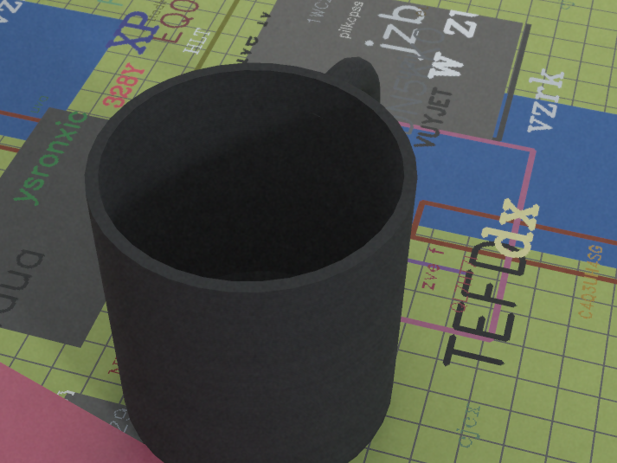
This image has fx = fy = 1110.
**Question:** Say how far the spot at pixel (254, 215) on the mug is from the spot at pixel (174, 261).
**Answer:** Roughly 0.026 meters.

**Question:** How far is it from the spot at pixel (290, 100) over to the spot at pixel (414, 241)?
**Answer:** Roughly 0.083 meters.

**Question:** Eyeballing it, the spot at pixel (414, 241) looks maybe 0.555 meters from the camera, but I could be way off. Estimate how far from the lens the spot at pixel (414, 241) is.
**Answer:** Roughly 0.349 meters.

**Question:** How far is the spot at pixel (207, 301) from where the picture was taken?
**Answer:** Roughly 0.232 meters.

